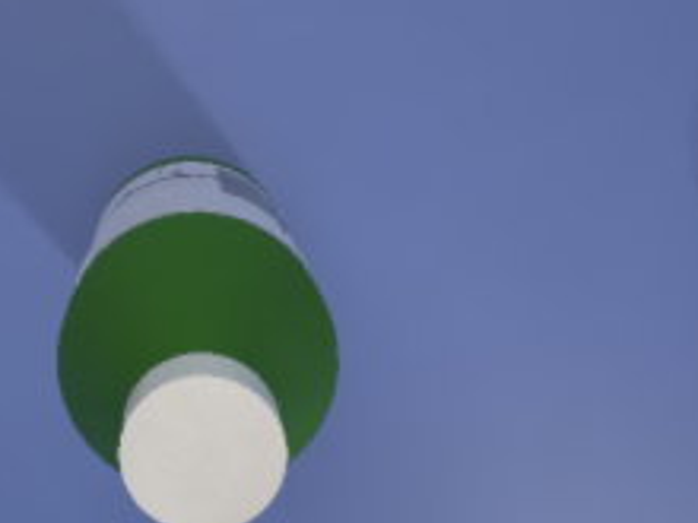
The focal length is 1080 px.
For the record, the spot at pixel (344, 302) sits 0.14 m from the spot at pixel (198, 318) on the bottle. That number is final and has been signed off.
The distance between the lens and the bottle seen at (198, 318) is 0.191 m.
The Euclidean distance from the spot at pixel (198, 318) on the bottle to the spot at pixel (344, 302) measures 0.14 m.
